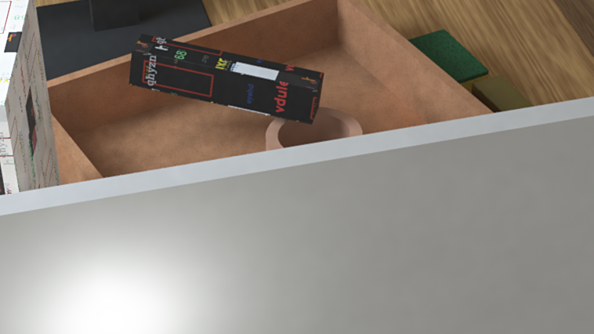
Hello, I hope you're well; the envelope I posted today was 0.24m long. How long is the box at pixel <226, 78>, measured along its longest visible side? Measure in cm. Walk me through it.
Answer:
Distance from the camera ≈ 174.0 cm
Edges: (131, 58), (319, 99)
Apparent size = sqrt((319 - 131)^2 + (99 - 58)^2) = 192 px
Focal length ≈ 1670 px
Real size = distance from the camera * apparent size / focal length = 174.0 * 192 / 1670 = 20.0 cm
